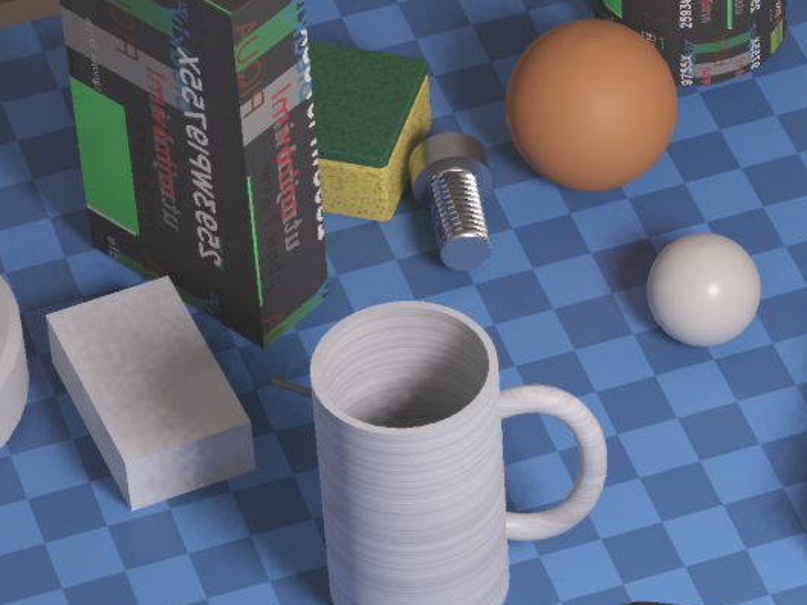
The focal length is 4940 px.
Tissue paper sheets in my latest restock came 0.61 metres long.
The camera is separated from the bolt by 1.9 metres.
